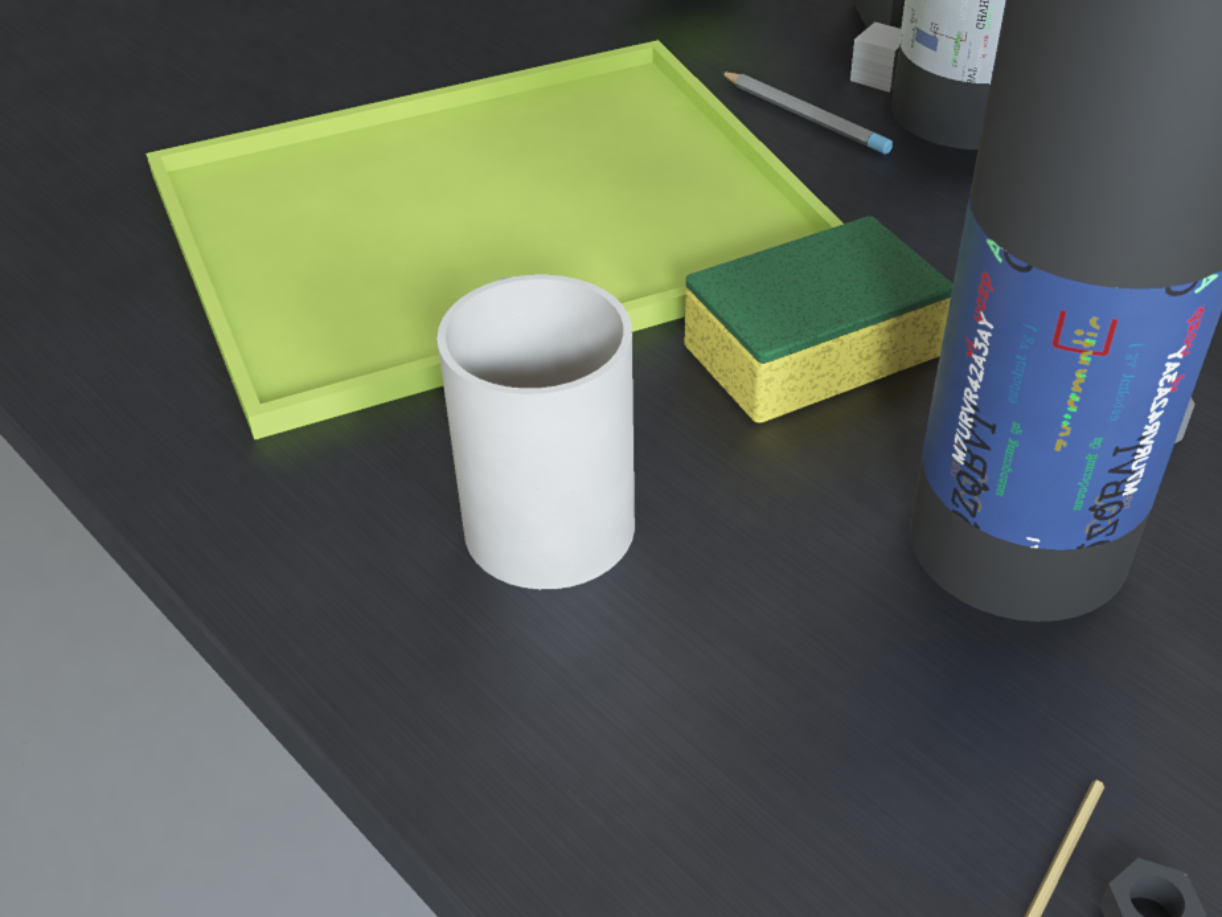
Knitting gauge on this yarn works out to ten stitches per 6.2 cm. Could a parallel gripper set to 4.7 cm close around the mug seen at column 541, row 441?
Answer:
nope
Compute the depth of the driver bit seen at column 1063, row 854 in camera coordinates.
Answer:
45.6 cm
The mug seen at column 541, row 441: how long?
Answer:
12 cm
